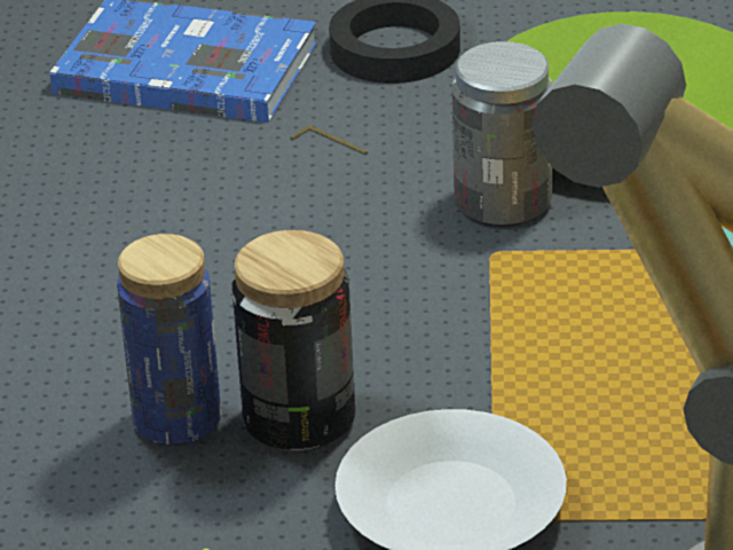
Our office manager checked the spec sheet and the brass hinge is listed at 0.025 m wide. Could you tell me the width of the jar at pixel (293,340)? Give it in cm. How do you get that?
Depth: about 168.4 cm
Edge pixels: (236, 344), (350, 336)
Size in the image = sqrt((350 - 236)^2 + (344 - 336)^2) = 114 px
Focal length: about 2530 px
Real size = depth * size in the image / focal length = 168.4 * 114 / 2530 = 7.6 cm
